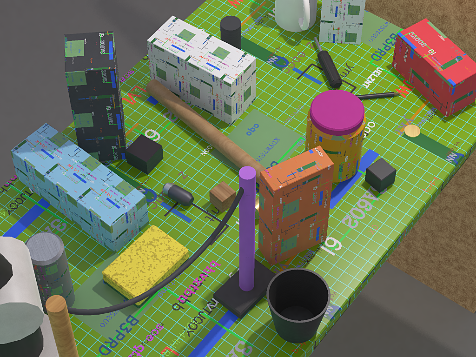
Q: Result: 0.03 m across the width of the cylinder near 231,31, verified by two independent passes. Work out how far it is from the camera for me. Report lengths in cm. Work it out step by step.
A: True span ≈ 3.0 cm (your figure)
Endpoints: (220, 33), (241, 33)
Span in the image = 241 − 220 = 21 px
Focal length ≈ 1130 px
Depth = focal length × true span ÷ span in the image = 1130 × 3.0 ÷ 21 = 161.4 cm
